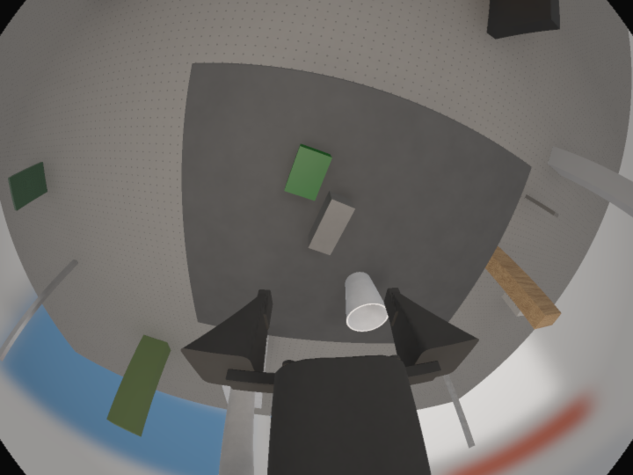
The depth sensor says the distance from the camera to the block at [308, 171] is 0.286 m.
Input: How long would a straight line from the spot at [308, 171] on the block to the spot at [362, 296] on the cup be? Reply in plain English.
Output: It comes to 0.198 m.
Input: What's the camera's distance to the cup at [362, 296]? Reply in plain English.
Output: 0.341 m.
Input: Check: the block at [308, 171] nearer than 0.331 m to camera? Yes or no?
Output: yes
